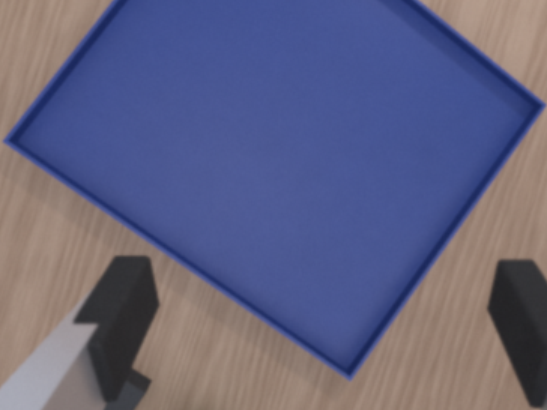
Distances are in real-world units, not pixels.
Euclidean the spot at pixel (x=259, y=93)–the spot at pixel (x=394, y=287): 15.8 centimetres
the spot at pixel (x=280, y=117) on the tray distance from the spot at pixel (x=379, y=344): 16.8 centimetres
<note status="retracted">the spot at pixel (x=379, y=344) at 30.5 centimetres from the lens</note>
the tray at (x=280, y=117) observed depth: 29.3 centimetres
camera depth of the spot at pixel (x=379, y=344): 31.3 centimetres
